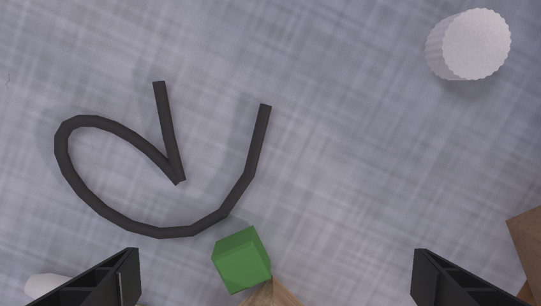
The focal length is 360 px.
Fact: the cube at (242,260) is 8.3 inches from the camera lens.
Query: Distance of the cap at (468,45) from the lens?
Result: 7.7 inches.
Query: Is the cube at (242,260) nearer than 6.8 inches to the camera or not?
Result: No.
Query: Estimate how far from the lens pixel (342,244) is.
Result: 9.4 inches.
